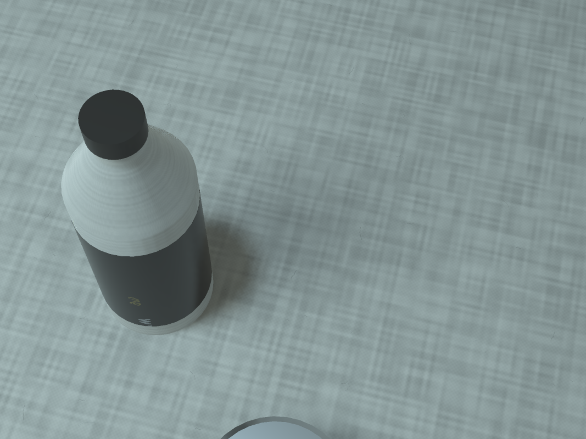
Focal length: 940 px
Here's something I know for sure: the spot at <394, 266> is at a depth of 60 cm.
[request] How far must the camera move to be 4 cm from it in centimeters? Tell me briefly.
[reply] That would be 56 cm.
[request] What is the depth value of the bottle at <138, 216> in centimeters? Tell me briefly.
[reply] 45.5 cm.
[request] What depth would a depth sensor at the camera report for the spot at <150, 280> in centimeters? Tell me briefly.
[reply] That's 50.6 cm.
